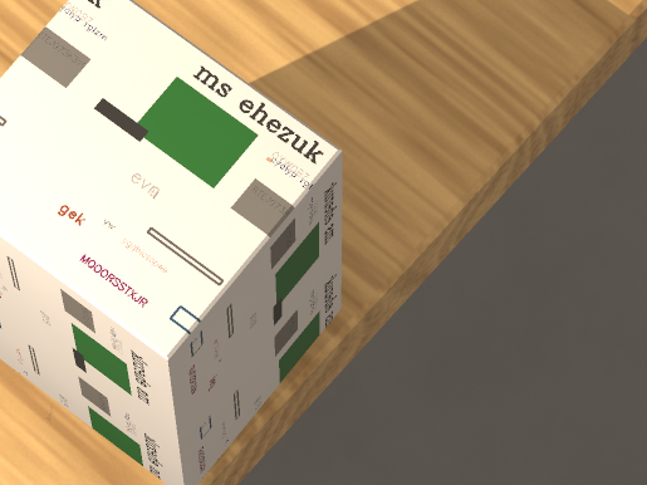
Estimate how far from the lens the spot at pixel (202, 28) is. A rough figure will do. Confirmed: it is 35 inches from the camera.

35 inches.

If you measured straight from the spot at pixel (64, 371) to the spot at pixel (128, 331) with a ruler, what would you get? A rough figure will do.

3 inches.

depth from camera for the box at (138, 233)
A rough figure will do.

30 inches.

